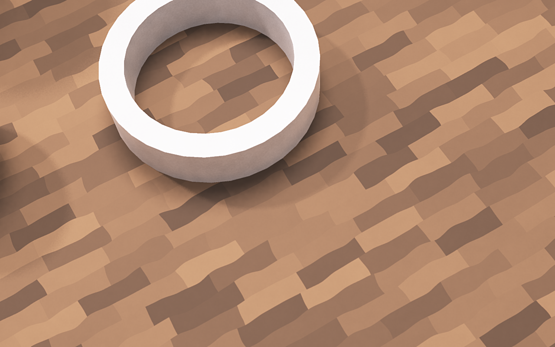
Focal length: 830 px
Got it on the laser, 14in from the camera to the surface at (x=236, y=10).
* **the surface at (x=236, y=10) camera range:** 14in
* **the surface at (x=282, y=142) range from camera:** 12.7in
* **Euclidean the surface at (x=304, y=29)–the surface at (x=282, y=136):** 1.9in
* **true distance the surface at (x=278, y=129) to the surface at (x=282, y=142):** 0.4in
